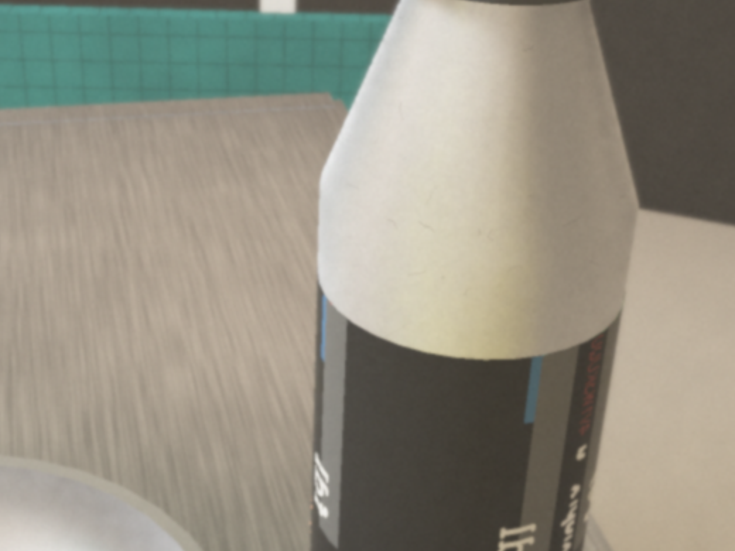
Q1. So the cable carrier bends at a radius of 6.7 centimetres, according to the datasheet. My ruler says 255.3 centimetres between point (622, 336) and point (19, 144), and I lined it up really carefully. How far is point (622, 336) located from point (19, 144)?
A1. 255.3 centimetres

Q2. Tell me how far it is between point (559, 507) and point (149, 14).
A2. 90.1 centimetres

